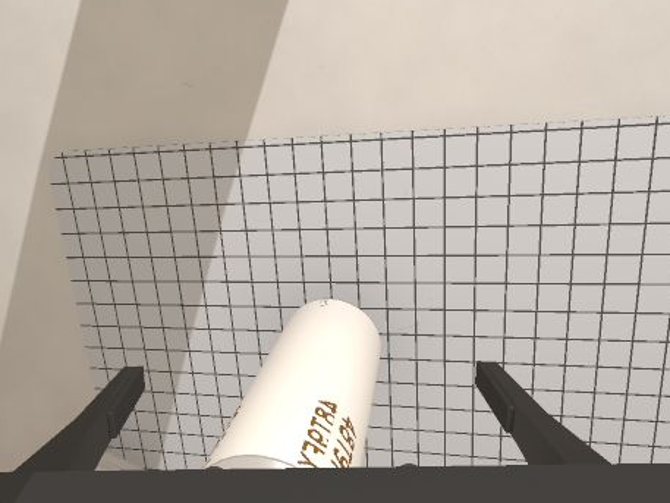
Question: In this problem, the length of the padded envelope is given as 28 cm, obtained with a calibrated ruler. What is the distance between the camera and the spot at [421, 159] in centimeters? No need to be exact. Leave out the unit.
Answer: 25

